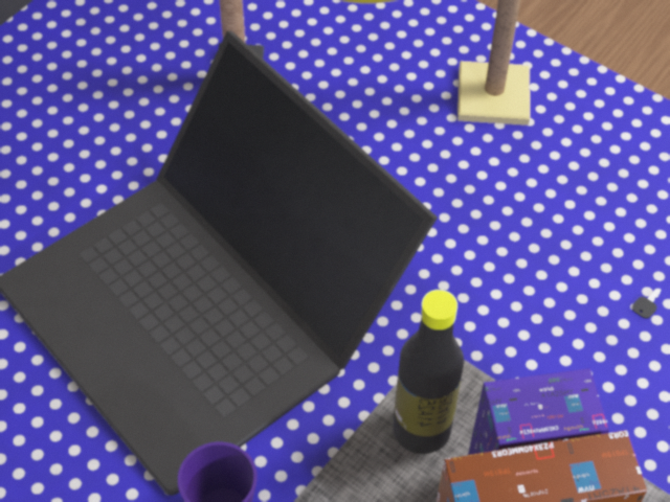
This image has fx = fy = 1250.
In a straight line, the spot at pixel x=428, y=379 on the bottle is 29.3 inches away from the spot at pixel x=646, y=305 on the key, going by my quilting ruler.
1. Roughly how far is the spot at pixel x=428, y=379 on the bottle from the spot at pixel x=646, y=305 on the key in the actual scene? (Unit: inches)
29.3 inches
